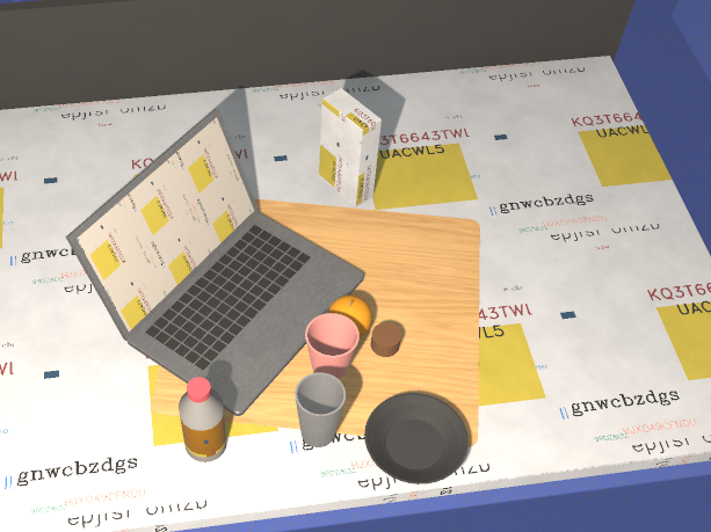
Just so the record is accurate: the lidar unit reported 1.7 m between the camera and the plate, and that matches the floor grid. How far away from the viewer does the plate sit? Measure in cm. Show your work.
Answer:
Distance from the camera = 170.0 cm, as given
No estimate is needed, so the answer is 170.0 cm.
